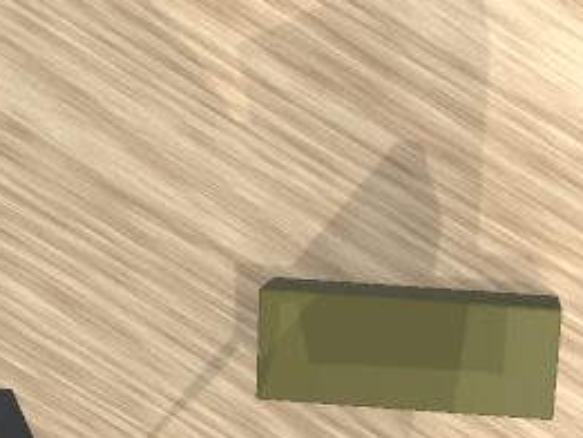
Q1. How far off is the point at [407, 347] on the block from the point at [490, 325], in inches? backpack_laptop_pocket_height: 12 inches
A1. It's about 0.6 inches.

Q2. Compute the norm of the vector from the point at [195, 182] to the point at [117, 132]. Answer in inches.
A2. 0.6 inches or so.

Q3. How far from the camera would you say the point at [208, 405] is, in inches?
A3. Close to 8.1 inches.

